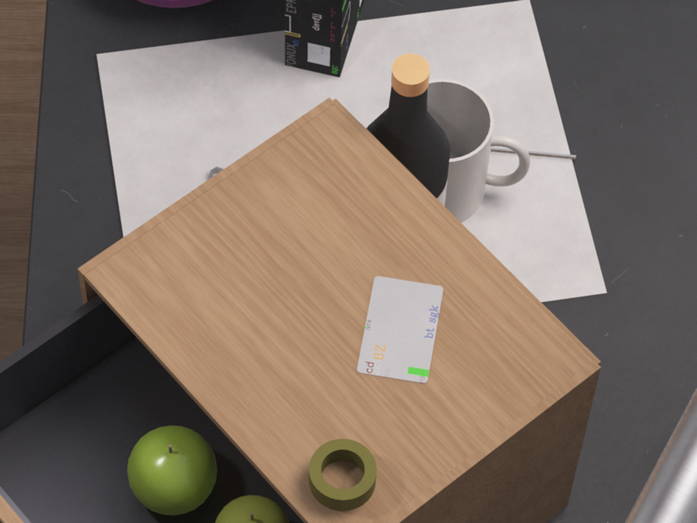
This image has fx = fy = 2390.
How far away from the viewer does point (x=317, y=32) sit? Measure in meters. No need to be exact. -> Approx. 2.2 meters.
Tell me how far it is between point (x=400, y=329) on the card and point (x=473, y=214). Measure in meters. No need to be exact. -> Approx. 0.4 meters.
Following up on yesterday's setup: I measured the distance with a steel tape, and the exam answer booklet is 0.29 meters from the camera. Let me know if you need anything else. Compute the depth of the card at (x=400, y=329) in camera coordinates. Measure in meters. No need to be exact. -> Approx. 1.8 meters.
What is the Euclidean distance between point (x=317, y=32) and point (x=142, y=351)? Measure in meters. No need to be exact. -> Approx. 0.4 meters.
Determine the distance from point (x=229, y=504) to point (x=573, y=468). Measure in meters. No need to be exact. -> Approx. 0.3 meters.
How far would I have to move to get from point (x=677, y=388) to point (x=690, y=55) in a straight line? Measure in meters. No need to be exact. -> Approx. 0.4 meters.
